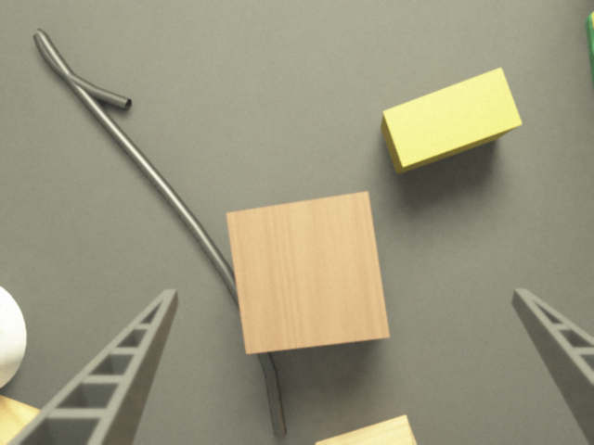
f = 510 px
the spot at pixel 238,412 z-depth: 24.8 cm
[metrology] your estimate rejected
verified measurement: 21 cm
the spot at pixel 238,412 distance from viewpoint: 21 cm
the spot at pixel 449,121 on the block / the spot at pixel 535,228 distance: 5.9 cm
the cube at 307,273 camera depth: 16.1 cm
